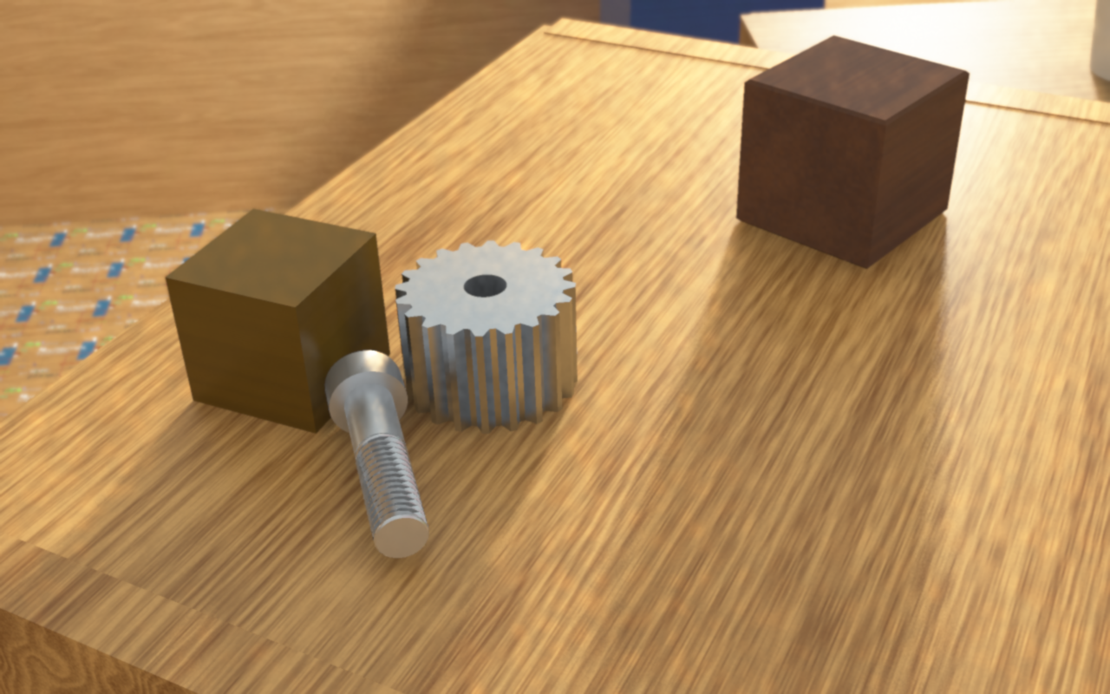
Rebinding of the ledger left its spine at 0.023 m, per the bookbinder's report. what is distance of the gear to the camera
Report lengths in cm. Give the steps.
Real span ≈ 3.5 cm
Edge pixels: (400, 343), (576, 330)
Apparent span = √((576 − 400)² + (343 − 330)²) = 176 px
Focal length ≈ 1290 px
Depth = focal length × real span ÷ apparent span = 1290 × 3.5 ÷ 176 = 25.7 cm
